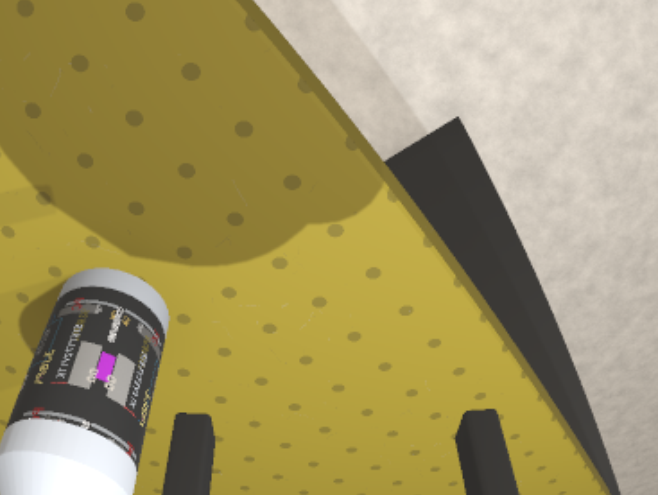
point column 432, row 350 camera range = 35 centimetres
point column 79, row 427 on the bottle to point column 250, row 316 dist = 12.5 centimetres
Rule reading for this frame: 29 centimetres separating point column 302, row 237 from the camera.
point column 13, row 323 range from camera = 32.4 centimetres
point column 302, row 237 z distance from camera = 29 centimetres
